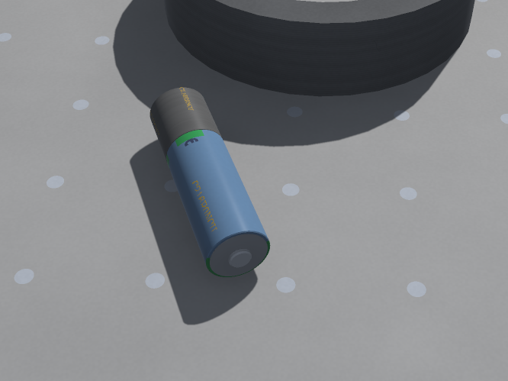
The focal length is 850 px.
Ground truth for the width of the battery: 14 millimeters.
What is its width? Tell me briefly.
From what you told me, 14 millimeters.
